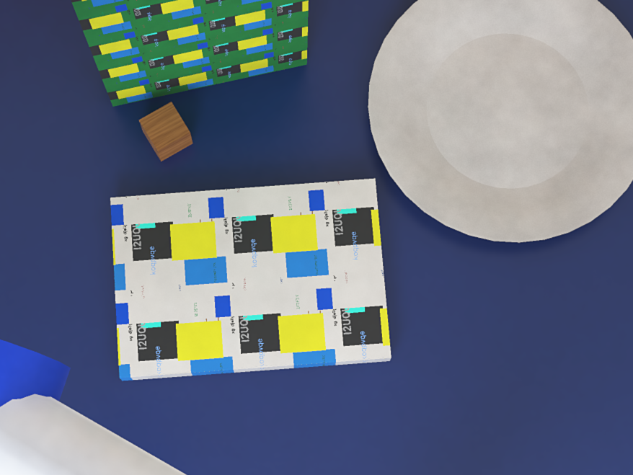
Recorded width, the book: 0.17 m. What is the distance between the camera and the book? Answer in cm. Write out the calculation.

Real size = 17.0 cm (as stated)
Edge pixels: (242, 188), (255, 370)
Size in pixels = √((255 - 242)² + (370 - 188)²) = 182 px
Focal length ≈ 1420 px
Distance = focal length · real size / size in pixels = 1420 · 17.0 / 182 = 132.6 cm
